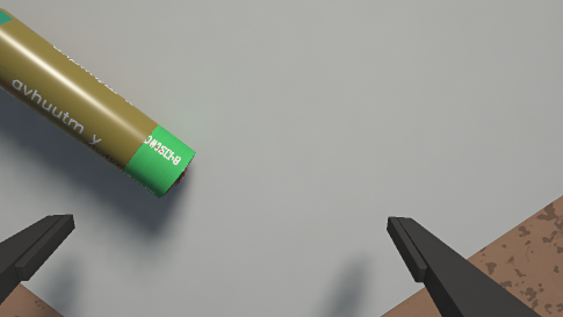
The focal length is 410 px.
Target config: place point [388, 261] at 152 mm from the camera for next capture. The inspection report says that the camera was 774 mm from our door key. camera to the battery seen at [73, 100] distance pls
Approximately 110 mm.

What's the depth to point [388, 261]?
It's 149 mm away.

